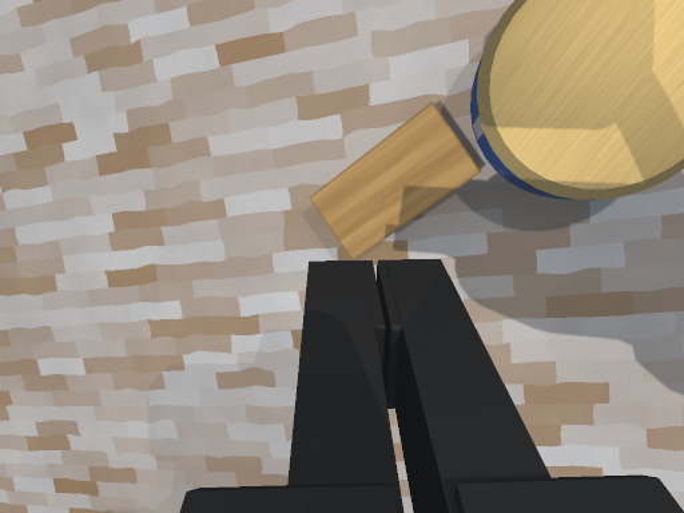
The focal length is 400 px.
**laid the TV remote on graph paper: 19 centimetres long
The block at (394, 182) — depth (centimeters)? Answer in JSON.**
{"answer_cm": 17.4}

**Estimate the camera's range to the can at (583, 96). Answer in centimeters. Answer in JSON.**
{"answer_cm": 14}

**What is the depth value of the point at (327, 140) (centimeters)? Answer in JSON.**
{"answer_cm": 19.7}

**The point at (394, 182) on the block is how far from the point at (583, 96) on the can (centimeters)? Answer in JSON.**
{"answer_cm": 7.4}

